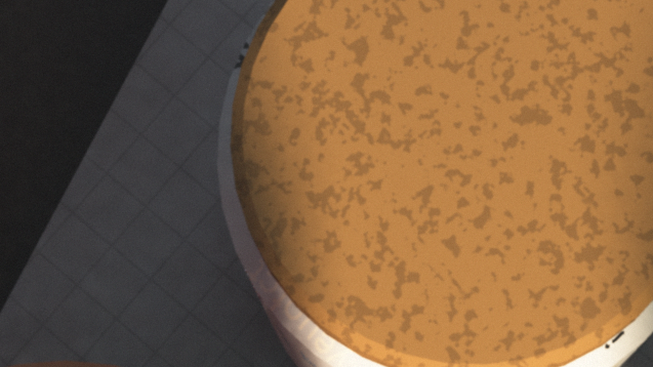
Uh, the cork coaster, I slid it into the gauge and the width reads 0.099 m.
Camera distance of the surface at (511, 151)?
0.412 m or so.

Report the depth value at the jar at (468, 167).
It's 0.412 m away.

